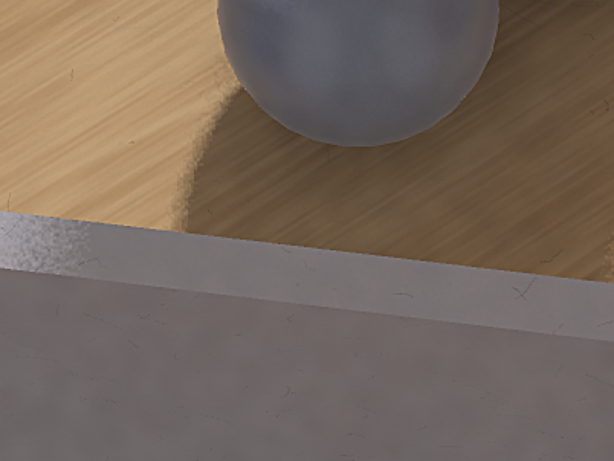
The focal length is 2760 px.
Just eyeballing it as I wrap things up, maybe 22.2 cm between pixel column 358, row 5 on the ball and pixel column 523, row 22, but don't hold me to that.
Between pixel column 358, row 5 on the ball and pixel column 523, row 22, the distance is 8 cm.
